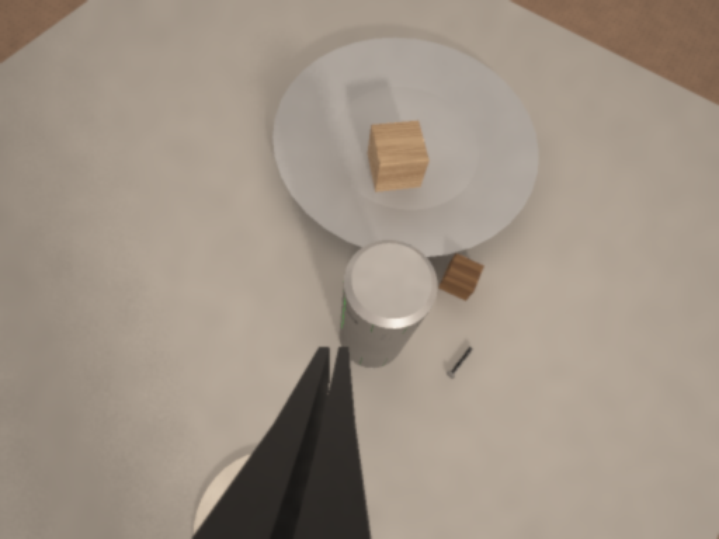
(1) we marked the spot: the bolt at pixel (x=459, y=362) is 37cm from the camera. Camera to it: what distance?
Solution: 37cm
